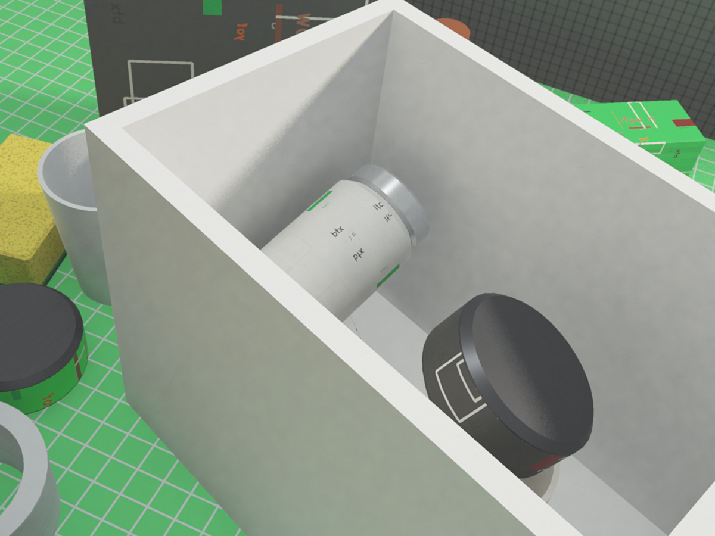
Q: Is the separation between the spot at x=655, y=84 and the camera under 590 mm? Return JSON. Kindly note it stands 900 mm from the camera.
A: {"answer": false}
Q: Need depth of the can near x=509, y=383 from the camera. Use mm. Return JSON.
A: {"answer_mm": 388}
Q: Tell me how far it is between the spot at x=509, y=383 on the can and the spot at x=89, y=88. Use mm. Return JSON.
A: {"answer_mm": 528}
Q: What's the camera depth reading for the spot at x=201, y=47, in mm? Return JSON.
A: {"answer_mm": 619}
